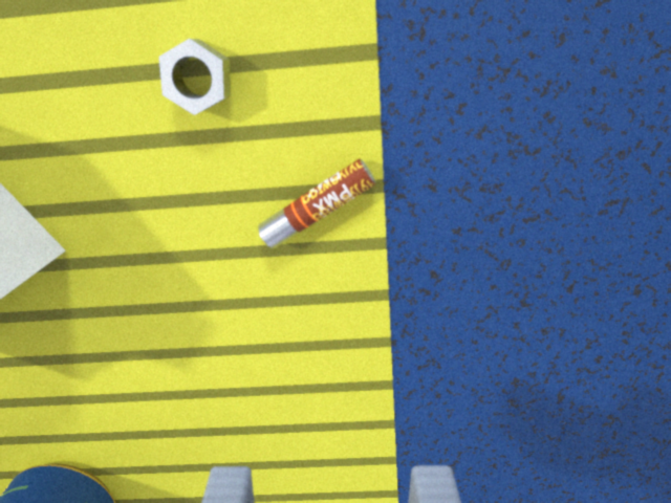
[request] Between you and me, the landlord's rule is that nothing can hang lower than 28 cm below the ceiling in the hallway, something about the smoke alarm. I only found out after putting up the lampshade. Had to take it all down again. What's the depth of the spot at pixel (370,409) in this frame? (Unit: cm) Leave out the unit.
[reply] 21.2
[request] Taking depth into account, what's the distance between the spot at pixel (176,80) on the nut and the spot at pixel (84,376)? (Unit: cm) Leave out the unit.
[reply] 13.8
